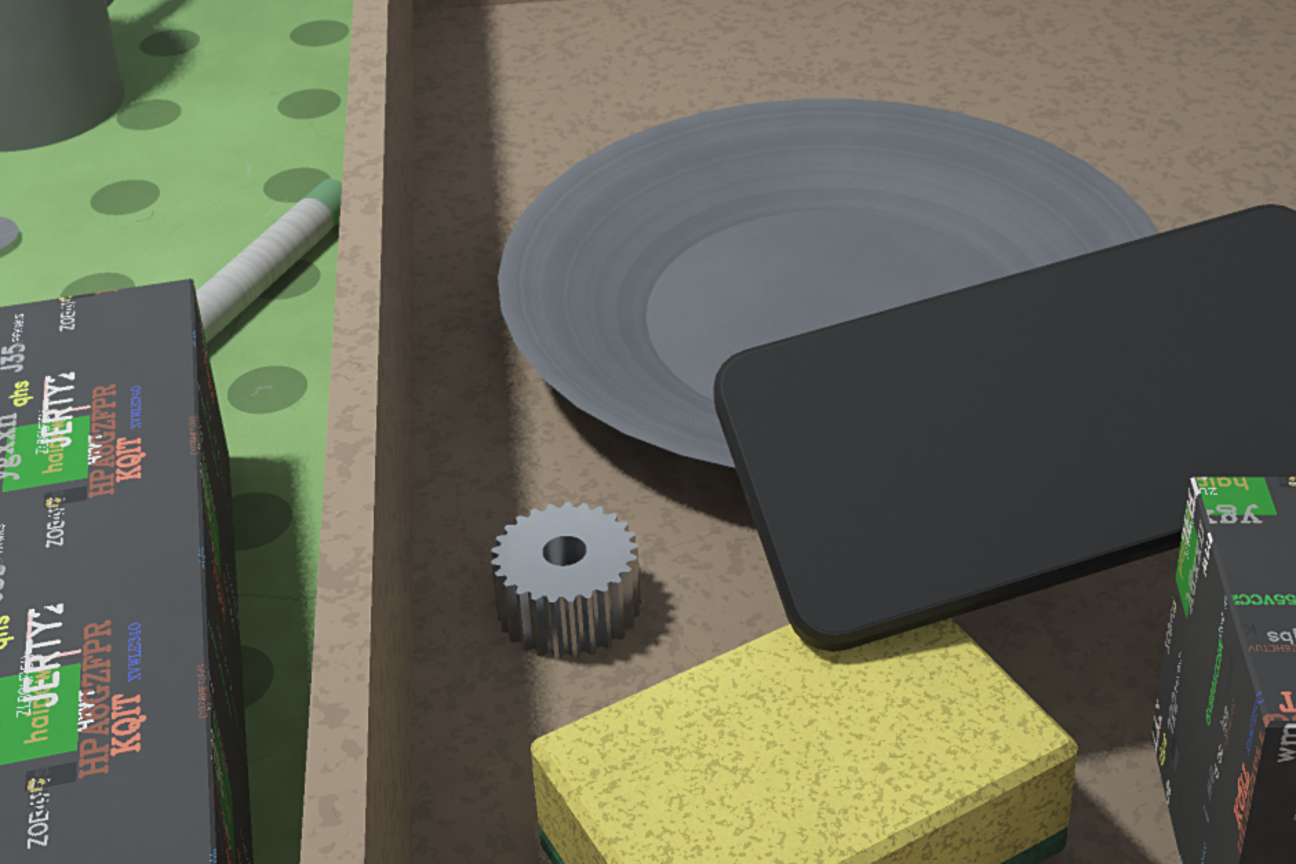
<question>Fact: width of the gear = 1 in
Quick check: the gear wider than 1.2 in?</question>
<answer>No.</answer>
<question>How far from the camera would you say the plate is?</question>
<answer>17.5 in.</answer>
